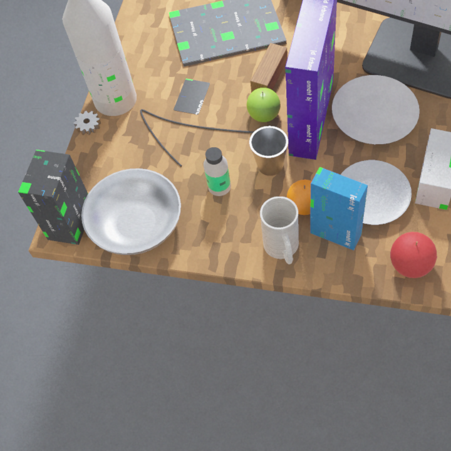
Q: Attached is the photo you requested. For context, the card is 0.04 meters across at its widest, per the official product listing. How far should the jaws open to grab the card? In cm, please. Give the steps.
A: Physical span = 4.0 cm, as given
No estimate is needed, so the answer is 4.0 cm.
